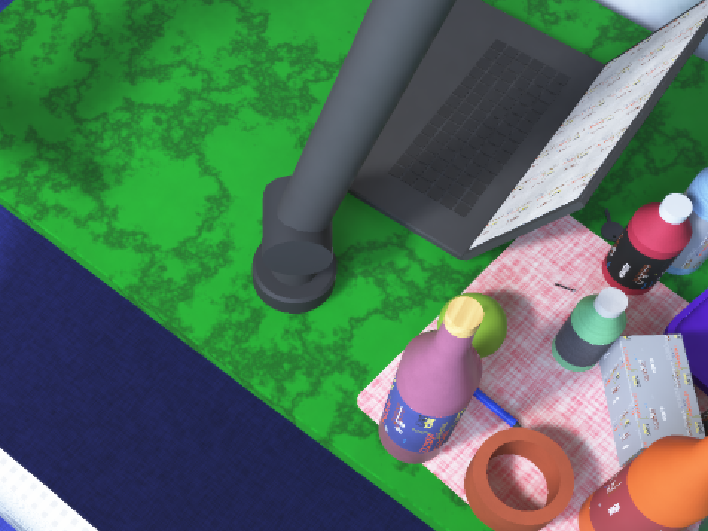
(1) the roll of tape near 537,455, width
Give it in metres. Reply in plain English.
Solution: Just about 0.113m.
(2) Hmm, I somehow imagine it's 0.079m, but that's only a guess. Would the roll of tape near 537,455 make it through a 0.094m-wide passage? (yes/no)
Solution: no
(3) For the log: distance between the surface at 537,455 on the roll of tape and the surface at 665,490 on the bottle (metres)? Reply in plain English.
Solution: Around 0.205m.
